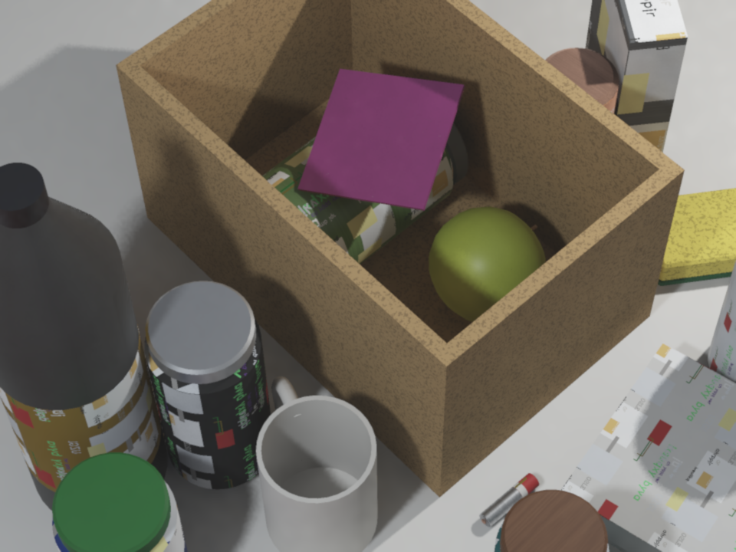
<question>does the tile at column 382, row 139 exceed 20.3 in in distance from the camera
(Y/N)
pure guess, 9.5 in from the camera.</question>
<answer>Y</answer>
